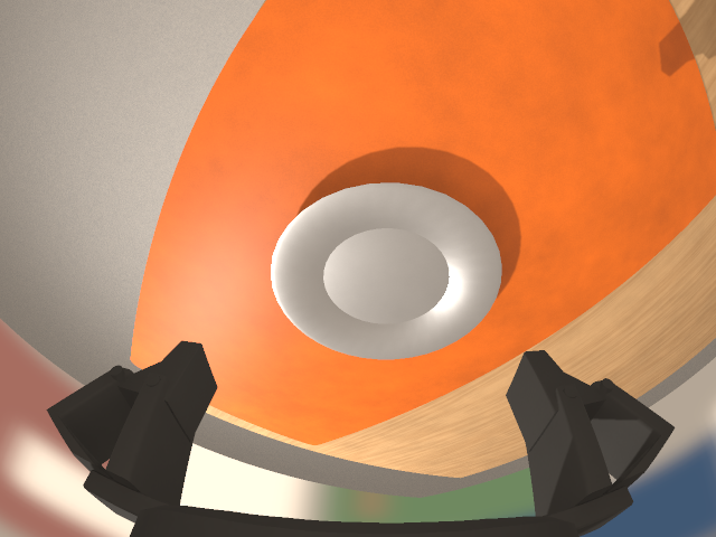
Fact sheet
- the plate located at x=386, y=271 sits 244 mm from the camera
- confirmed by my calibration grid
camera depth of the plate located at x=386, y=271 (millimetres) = 244
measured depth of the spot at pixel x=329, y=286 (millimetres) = 259
